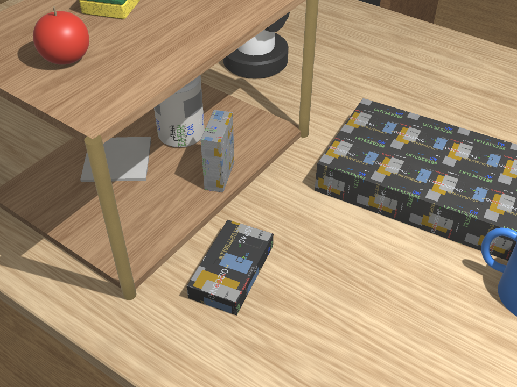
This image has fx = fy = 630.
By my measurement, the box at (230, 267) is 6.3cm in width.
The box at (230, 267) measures 6.3cm across.
